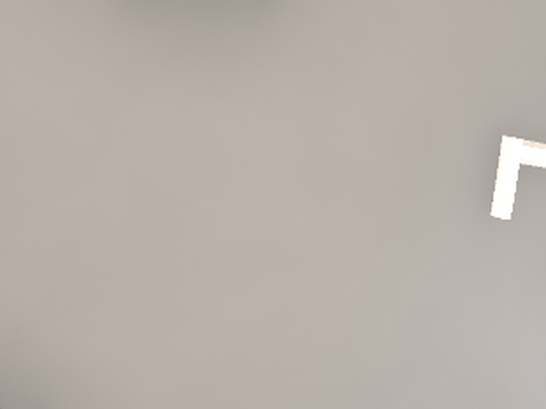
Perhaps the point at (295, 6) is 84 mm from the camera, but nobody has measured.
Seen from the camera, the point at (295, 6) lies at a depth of 181 mm.
